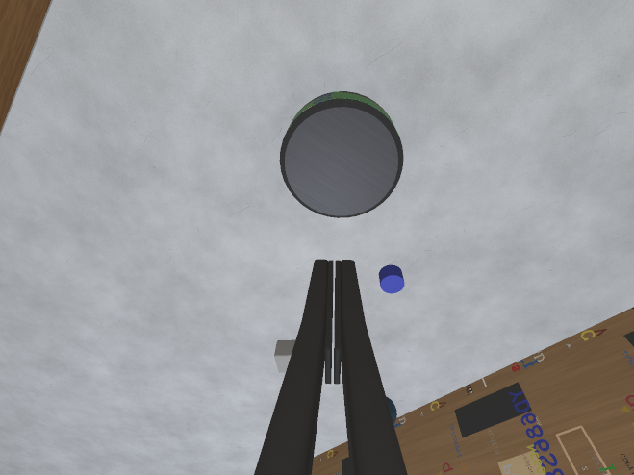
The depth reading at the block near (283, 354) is 360 millimetres.
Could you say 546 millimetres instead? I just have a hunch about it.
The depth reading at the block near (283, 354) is 360 millimetres.
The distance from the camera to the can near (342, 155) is 220 millimetres.
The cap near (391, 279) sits 299 millimetres from the camera.
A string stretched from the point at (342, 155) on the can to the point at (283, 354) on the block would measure 235 millimetres.
